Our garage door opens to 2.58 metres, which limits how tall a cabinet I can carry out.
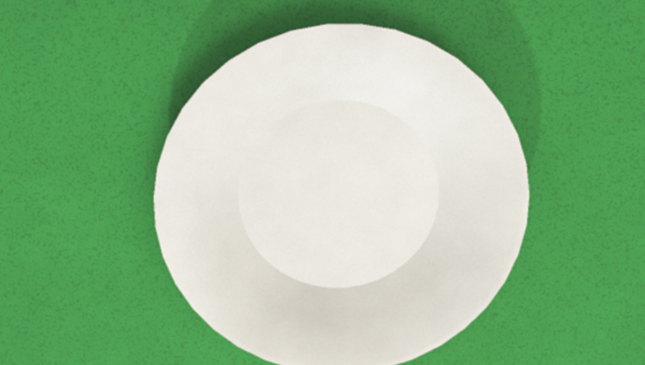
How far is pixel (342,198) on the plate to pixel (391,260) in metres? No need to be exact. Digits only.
0.04
